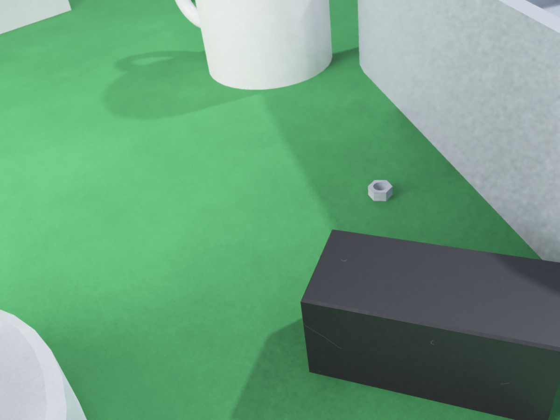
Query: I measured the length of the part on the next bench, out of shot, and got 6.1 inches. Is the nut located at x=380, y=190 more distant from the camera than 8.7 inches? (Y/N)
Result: Y.
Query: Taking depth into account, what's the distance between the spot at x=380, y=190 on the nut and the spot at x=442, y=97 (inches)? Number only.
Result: 2.2
